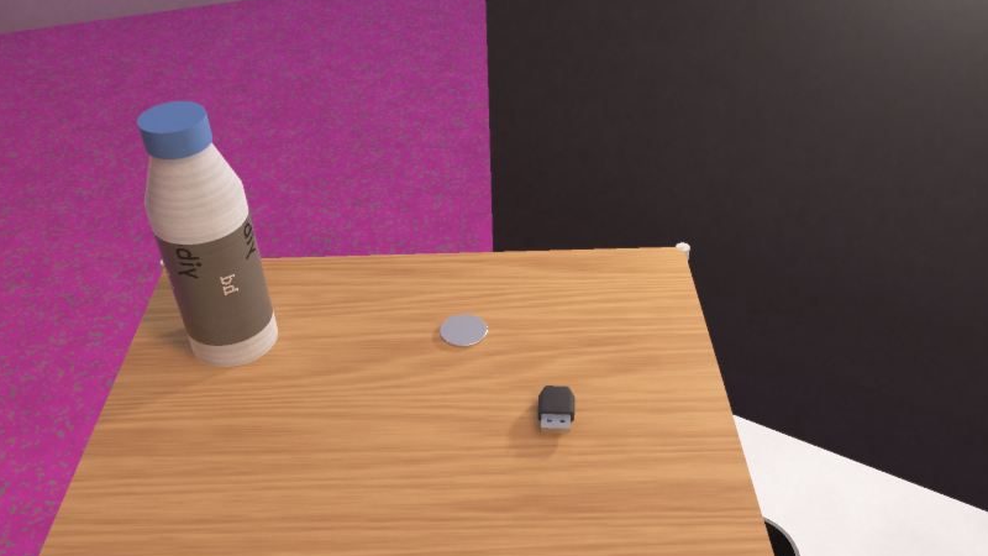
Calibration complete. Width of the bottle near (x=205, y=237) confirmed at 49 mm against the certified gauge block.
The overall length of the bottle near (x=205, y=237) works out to 149 mm.
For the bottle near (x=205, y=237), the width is 49 mm.
